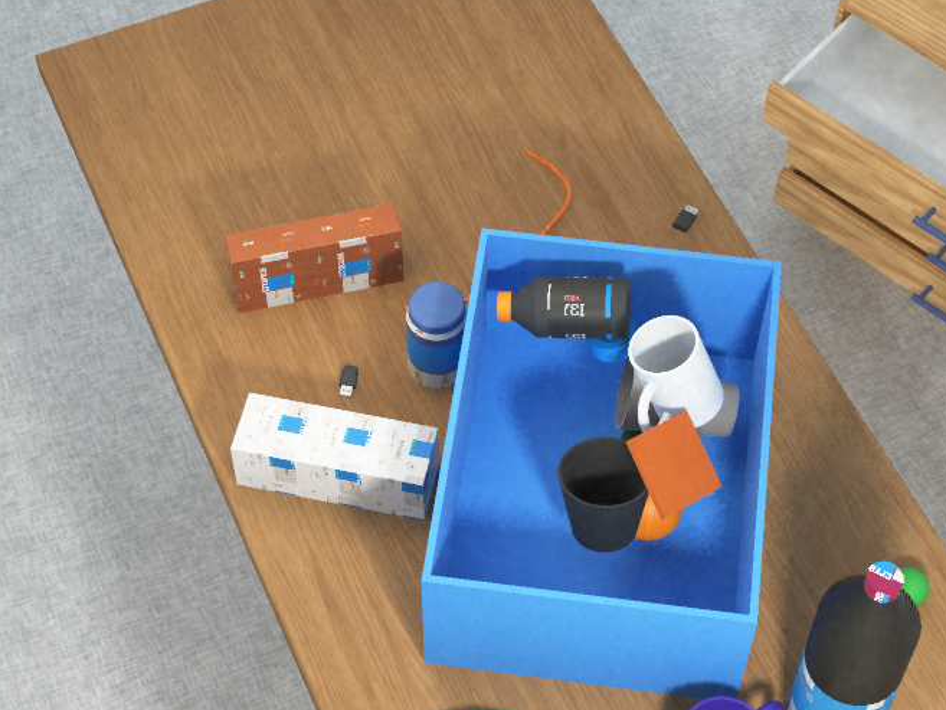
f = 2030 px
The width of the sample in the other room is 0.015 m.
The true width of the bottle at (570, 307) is 0.06 m.
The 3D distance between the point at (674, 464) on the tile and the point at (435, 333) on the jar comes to 0.3 m.
